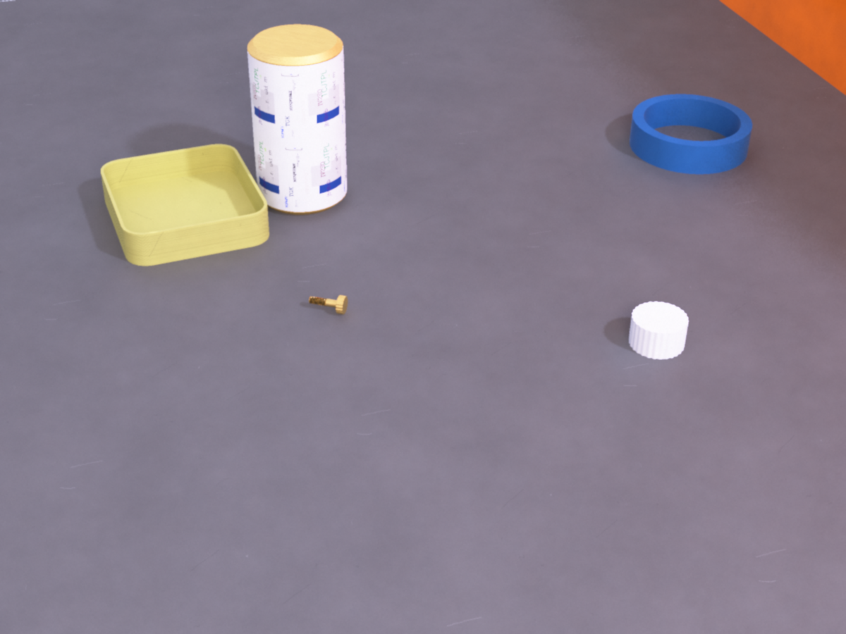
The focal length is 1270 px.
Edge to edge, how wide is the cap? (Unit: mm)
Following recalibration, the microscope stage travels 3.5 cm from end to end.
The cap: about 34 mm.
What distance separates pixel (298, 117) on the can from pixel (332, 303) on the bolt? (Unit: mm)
I'd say 143 mm.
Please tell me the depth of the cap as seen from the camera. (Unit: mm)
Somewhere near 770 mm.
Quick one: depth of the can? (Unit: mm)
Looks like 870 mm.
